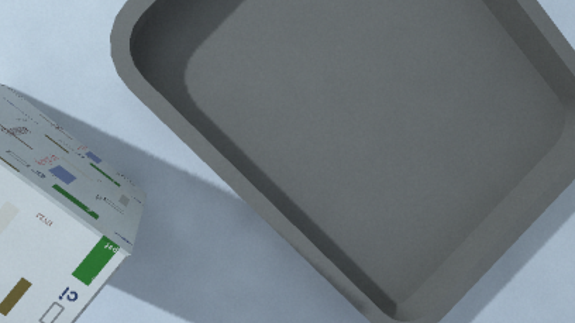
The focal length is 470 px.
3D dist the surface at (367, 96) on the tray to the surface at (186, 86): 77 millimetres
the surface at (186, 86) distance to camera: 186 millimetres
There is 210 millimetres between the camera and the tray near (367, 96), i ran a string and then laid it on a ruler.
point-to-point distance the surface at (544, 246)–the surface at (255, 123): 160 millimetres
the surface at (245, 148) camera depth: 199 millimetres
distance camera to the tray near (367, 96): 210 millimetres
